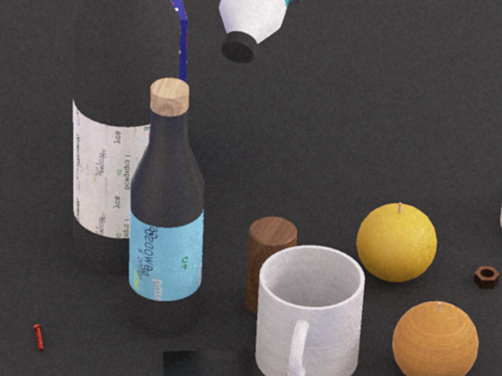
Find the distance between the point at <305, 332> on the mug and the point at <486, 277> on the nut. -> The distance is about 0.25 m.
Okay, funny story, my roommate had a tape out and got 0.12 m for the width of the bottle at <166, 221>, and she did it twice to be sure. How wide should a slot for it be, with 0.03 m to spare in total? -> That would be 0.15 m.
